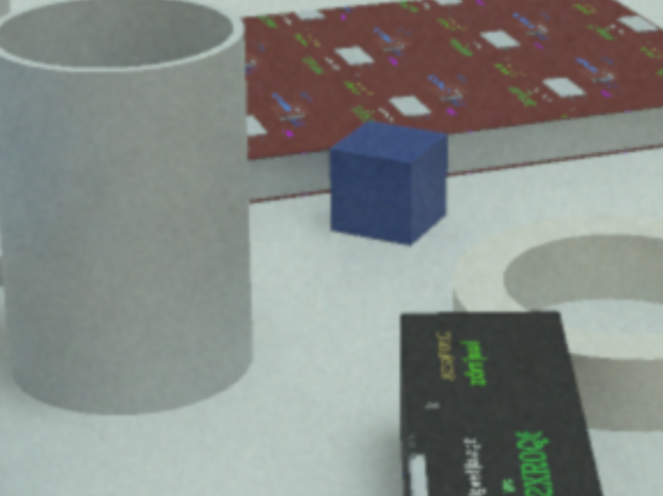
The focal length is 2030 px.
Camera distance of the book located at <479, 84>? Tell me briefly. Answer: 0.827 metres from the camera.
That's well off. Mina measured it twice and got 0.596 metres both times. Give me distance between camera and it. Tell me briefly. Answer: I'll go with the given 0.596 metres.
